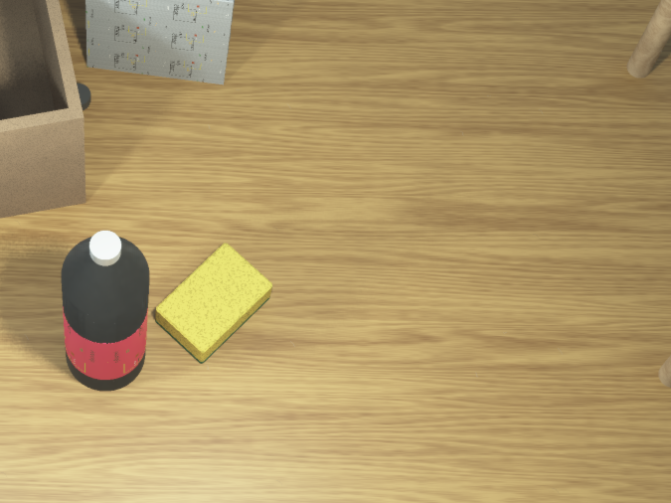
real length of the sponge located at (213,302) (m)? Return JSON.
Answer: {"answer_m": 0.12}
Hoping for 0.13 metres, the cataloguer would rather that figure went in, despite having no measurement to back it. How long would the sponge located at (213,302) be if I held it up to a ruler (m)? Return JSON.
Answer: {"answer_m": 0.12}
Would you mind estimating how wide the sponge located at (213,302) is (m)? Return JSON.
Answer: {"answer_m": 0.08}
